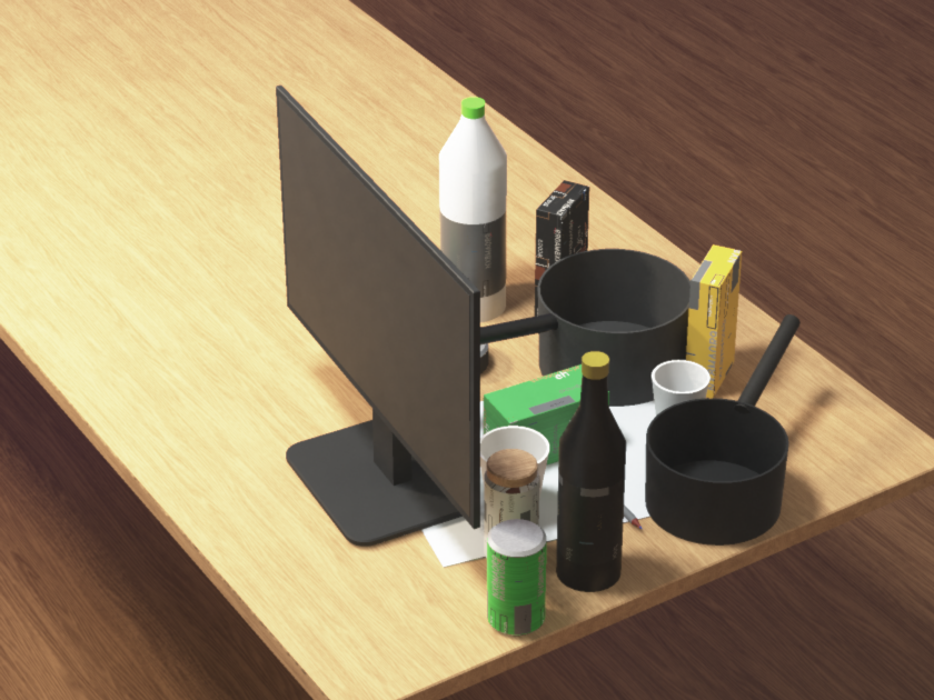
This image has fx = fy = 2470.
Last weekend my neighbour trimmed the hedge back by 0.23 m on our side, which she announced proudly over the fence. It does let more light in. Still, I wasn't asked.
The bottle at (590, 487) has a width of 0.07 m.
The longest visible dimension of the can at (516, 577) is 0.13 m.
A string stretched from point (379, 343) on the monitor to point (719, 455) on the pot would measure 0.46 m.
